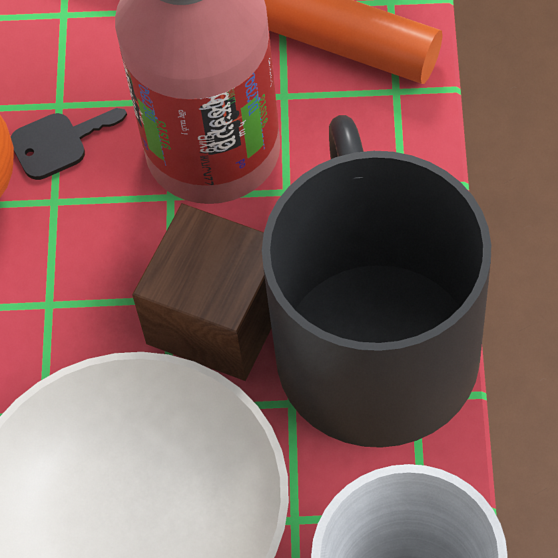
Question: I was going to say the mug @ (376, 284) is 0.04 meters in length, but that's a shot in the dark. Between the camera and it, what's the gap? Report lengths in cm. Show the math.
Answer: True size ≈ 11.7 cm
Edge pixels: (356, 444), (387, 151)
Apparent size = √((387 - 356)² + (444 - 151)²) = 295 px
Focal length ≈ 1700 px
Depth = focal length × true size / apparent size = 1700 × 11.7 / 295 = 67.4 cm
